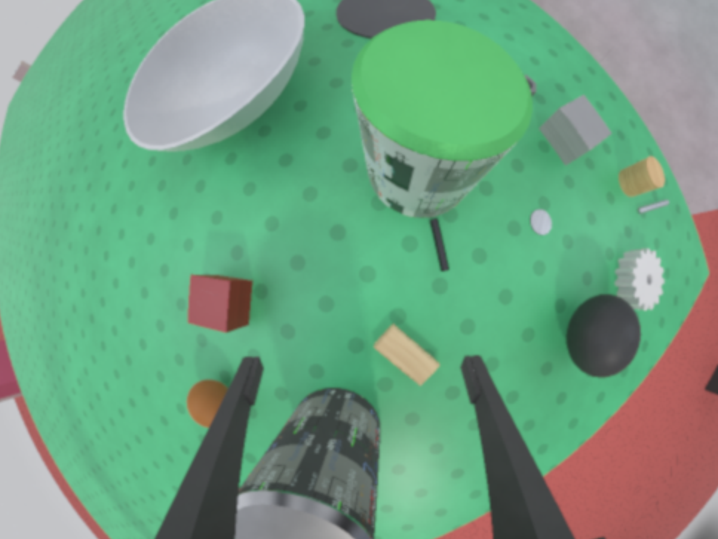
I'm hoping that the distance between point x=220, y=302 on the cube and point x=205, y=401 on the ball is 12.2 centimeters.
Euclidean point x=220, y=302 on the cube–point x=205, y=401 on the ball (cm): 7.6
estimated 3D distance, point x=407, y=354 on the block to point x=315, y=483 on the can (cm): 11
